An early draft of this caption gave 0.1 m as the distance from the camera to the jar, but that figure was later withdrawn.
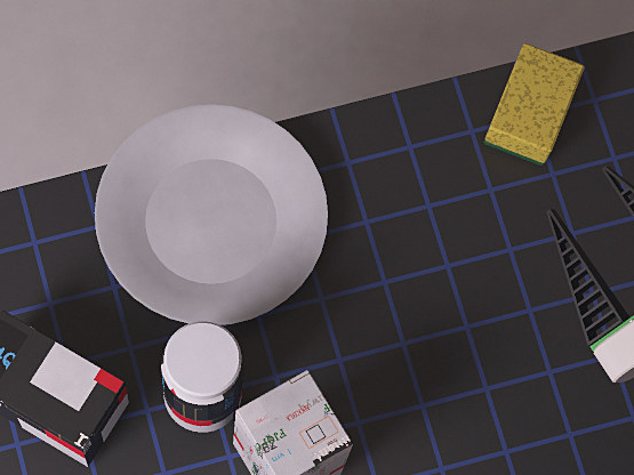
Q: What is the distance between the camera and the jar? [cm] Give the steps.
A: Real size: about 6.3 cm
Edges: (162, 376), (242, 376)
Apparent size = 242 - 162 = 80 px
Focal length: about 1730 px
Distance from the camera = focal length * real size / apparent size = 1730 * 6.3 / 80 = 136.2 cm
